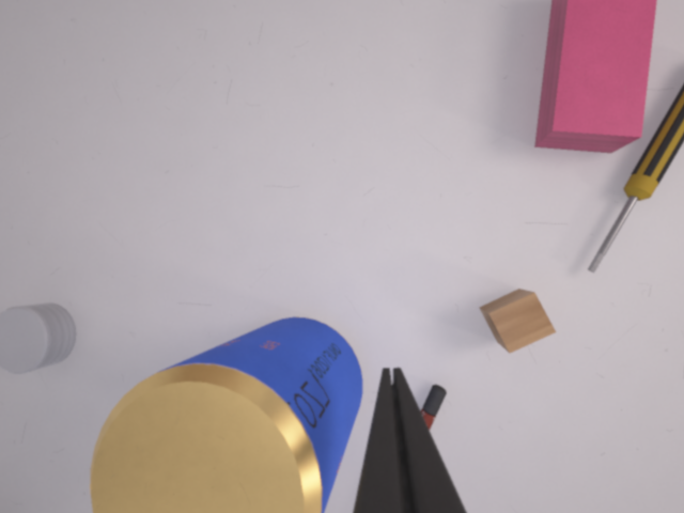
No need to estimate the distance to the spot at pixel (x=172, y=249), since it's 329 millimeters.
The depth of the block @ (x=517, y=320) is 246 millimeters.
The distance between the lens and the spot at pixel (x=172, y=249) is 329 millimeters.
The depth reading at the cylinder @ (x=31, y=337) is 316 millimeters.
